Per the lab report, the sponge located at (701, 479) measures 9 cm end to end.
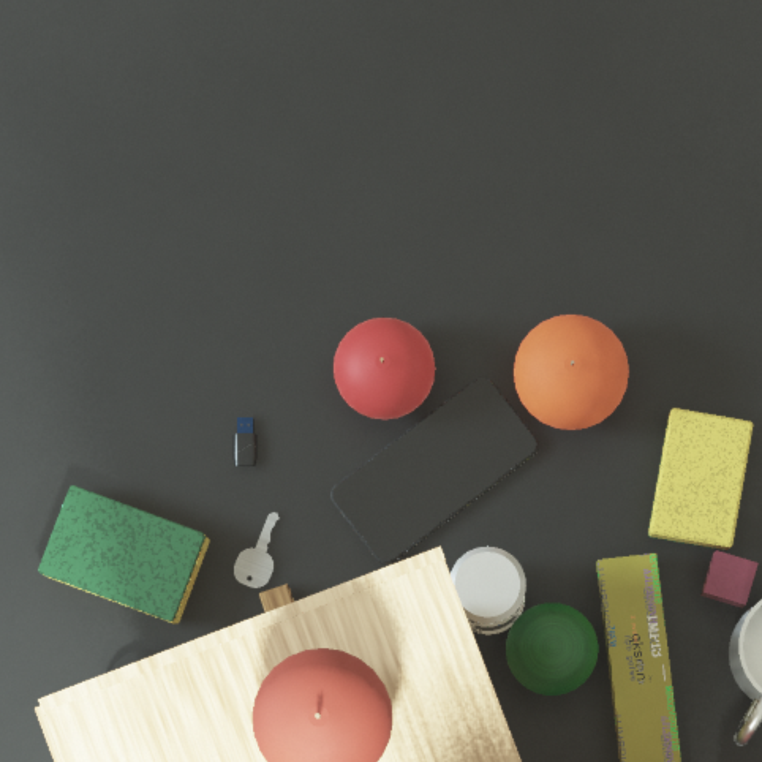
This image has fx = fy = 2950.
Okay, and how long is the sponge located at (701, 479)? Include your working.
Physical span ≈ 9.0 cm, as given
There's nothing to calculate: the length is 9.0 cm.
